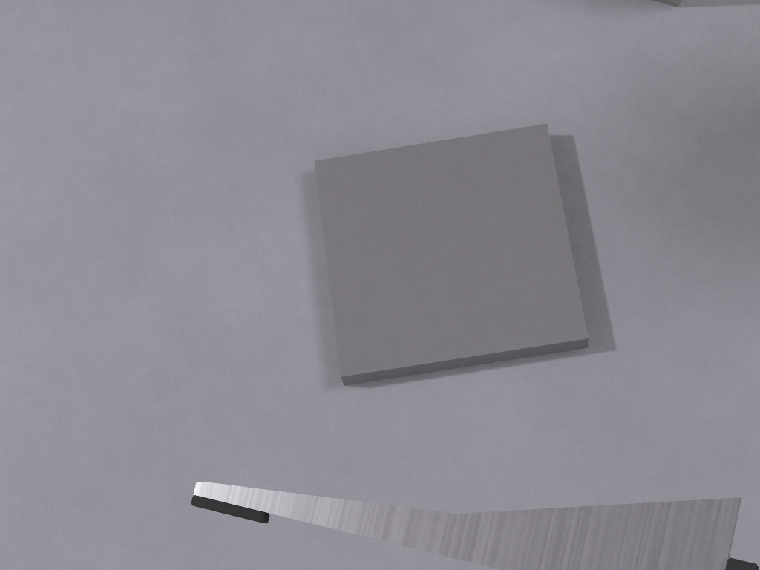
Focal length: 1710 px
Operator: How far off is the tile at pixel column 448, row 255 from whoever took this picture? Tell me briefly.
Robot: Close to 20.6 inches.
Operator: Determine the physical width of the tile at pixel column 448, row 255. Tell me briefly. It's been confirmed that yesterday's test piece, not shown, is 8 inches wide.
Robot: Roughly 2.9 inches.
